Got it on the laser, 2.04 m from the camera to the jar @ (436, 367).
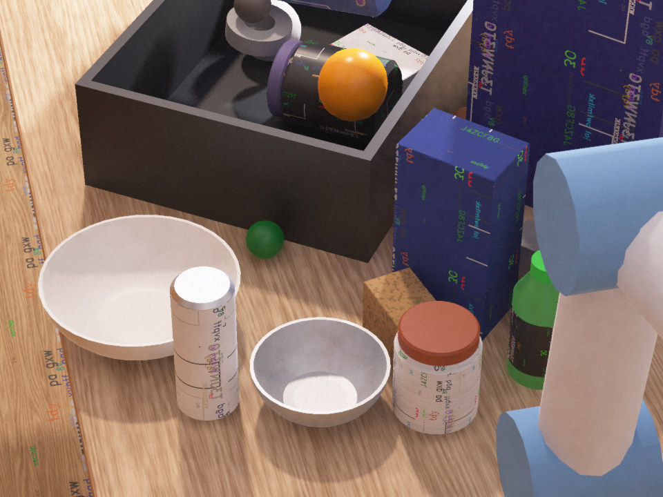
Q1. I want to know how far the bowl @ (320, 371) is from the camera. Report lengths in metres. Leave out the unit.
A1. 2.18

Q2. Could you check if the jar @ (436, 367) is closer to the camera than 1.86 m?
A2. no

